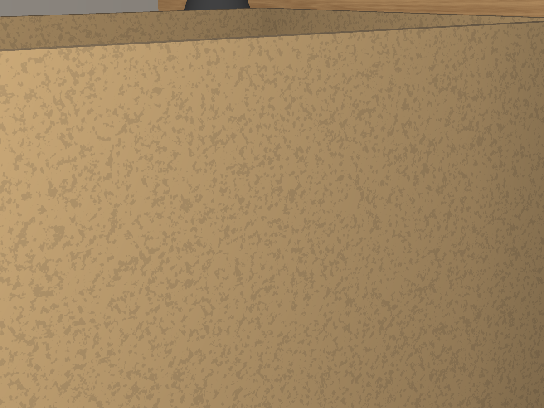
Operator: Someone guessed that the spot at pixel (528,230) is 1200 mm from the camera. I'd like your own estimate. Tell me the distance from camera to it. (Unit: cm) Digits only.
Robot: 43.9
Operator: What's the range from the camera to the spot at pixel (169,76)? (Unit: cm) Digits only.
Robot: 32.7
